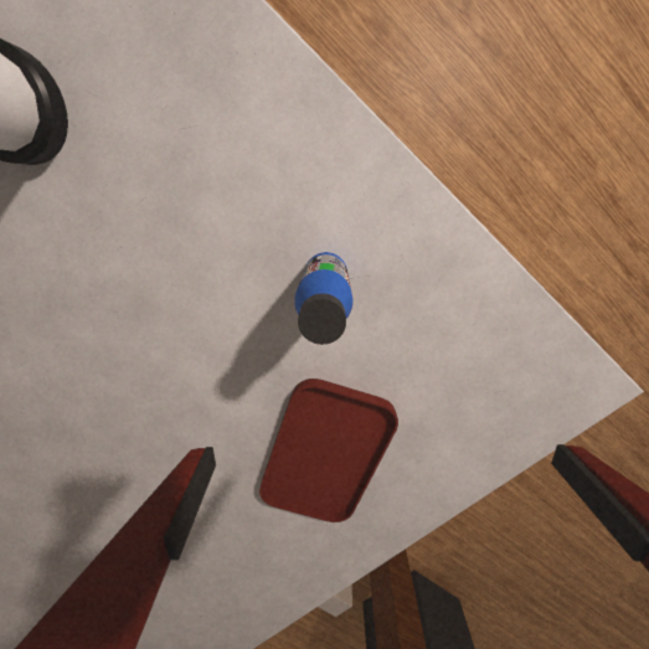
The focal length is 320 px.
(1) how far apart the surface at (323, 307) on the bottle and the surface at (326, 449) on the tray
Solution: 26.4 centimeters
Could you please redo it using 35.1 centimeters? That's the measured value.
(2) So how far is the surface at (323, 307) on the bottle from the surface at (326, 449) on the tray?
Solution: 35.1 centimeters
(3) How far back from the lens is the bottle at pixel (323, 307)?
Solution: 26 centimeters
